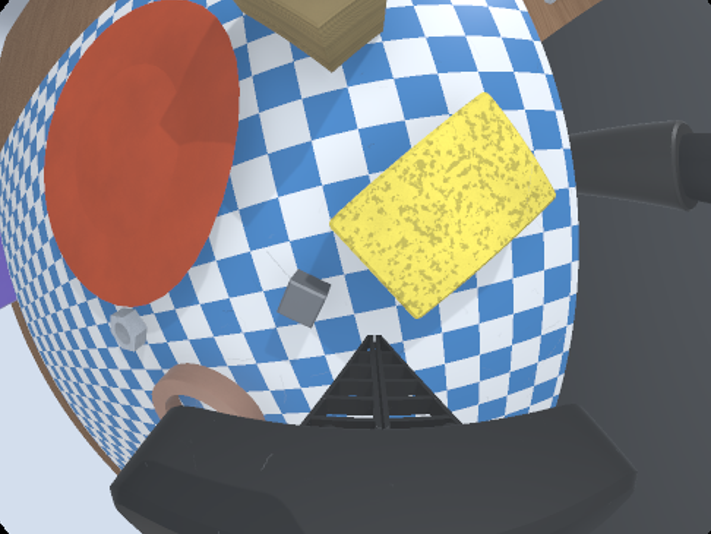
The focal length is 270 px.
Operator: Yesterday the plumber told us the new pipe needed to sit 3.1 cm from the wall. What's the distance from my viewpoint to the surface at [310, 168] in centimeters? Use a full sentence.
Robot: The surface at [310, 168] is at a depth of 14.5 cm.
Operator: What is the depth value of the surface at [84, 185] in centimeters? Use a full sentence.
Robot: Relative to the camera, the surface at [84, 185] sits at a depth of 14.4 cm.
